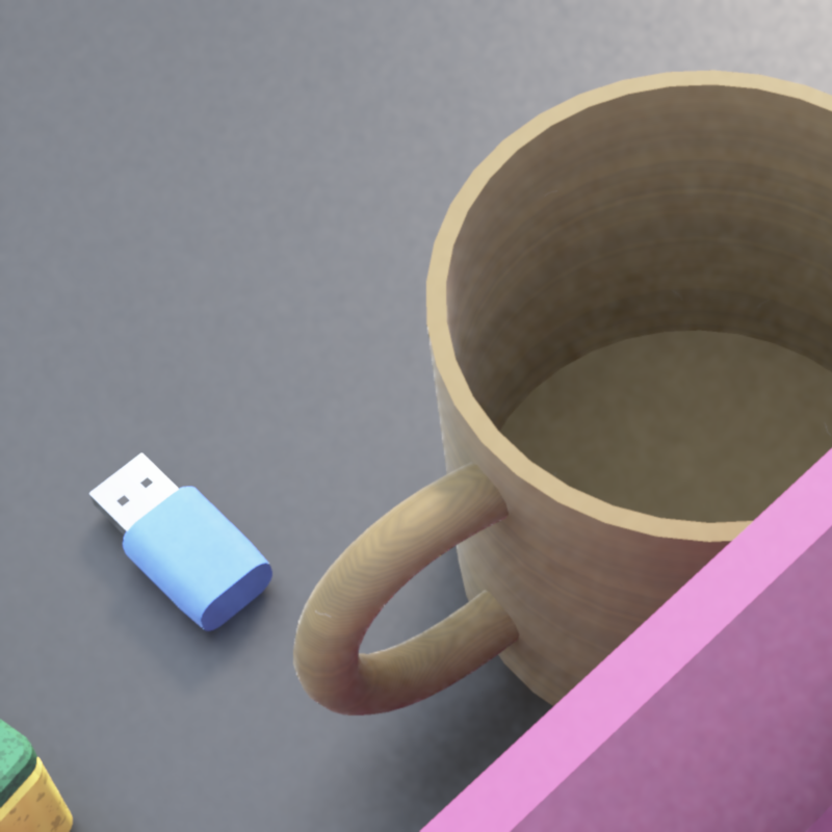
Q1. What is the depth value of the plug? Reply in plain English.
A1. The camera sees the plug at a depth of 0.386 m.

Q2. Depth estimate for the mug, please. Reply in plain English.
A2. The depth of the mug is 0.415 m.

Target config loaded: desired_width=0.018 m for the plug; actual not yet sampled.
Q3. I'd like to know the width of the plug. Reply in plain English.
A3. For the plug, the width is 0.016 m.

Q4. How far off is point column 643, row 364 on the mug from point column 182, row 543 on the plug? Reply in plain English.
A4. Taking depth into account, point column 182, row 543 on the plug and point column 643, row 364 on the mug are 0.091 m apart.

